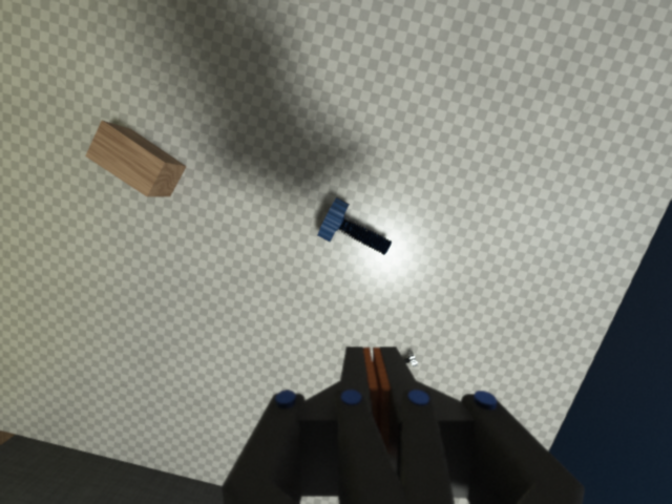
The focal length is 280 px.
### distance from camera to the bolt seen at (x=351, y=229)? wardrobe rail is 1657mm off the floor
It's roughly 313mm from the lens.

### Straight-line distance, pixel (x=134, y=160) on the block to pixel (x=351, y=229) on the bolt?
I'd say 239mm.

